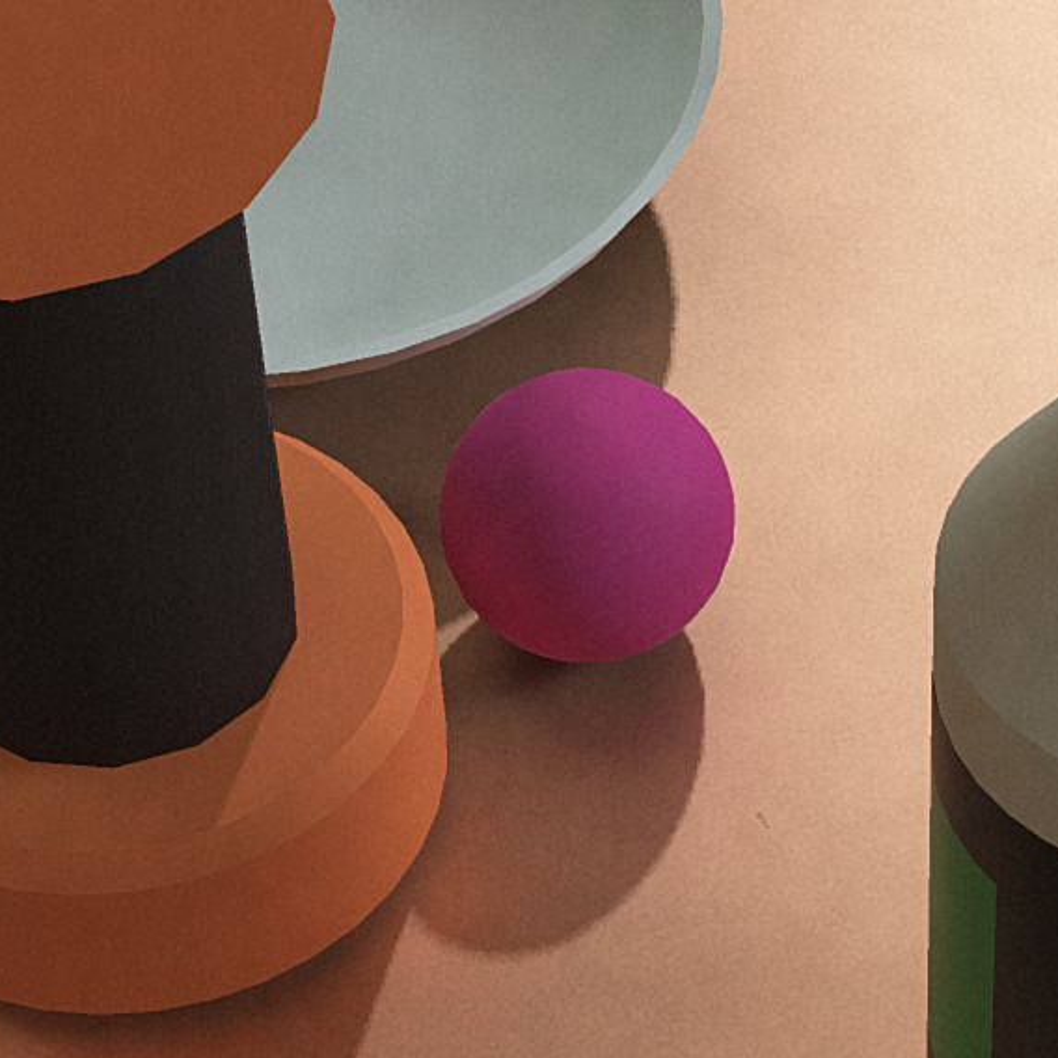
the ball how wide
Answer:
4.2 centimeters
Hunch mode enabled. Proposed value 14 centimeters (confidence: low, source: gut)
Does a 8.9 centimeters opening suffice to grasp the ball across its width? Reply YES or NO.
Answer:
YES
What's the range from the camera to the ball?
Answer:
69.3 centimeters
